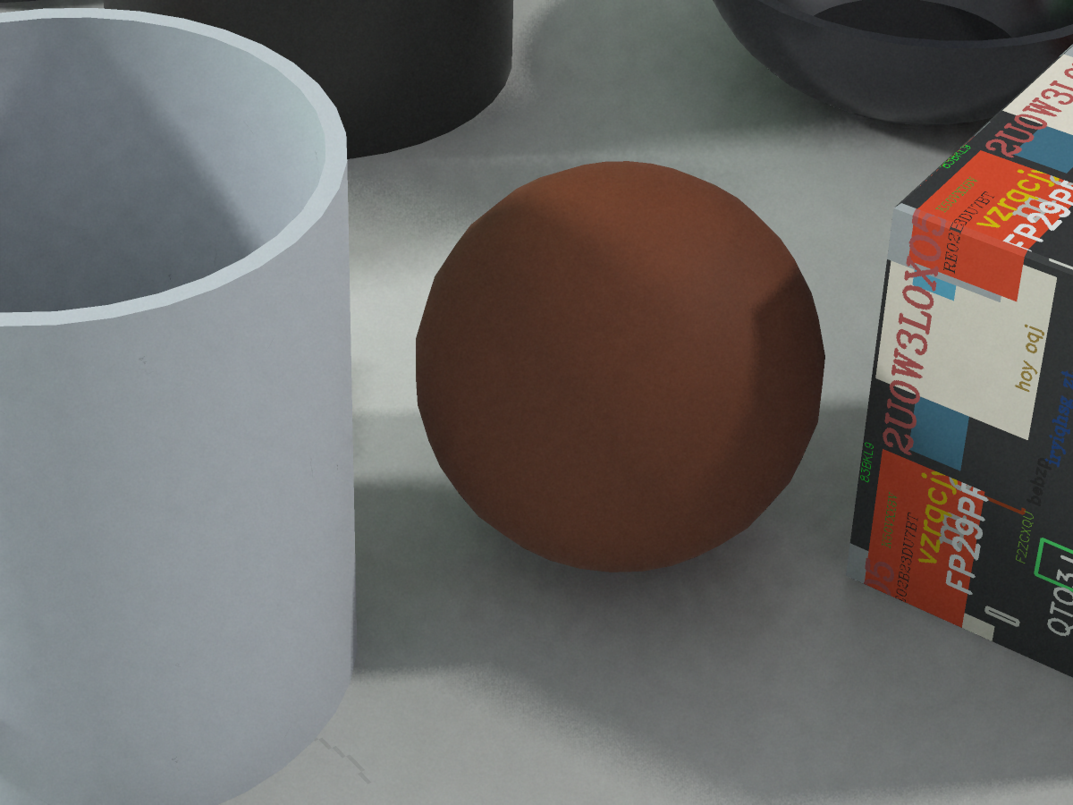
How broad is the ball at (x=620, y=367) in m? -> 0.065 meters
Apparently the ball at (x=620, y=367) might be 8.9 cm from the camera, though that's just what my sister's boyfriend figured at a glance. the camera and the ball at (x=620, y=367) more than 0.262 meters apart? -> yes
